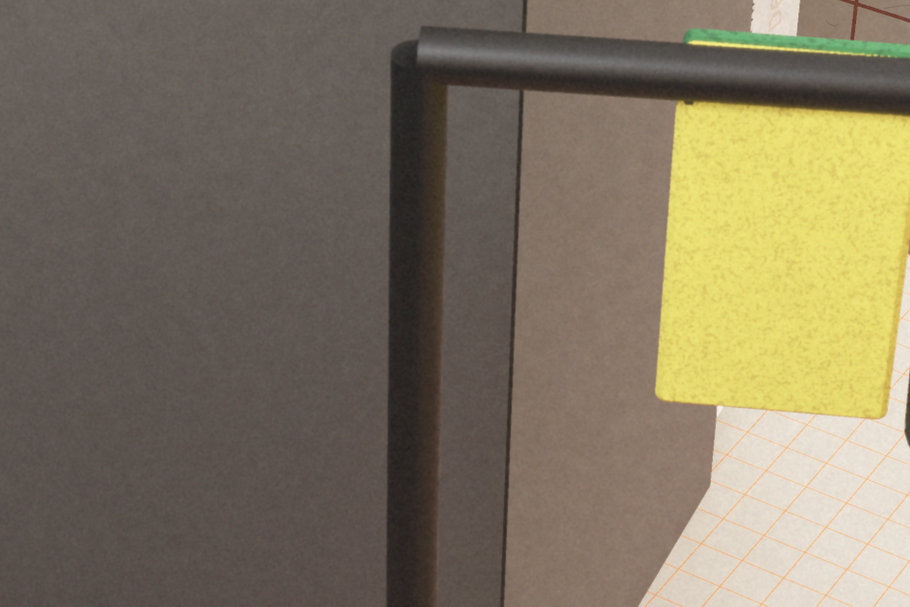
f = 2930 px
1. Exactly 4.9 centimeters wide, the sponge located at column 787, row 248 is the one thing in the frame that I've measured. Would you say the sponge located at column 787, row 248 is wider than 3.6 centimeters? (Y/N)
Y
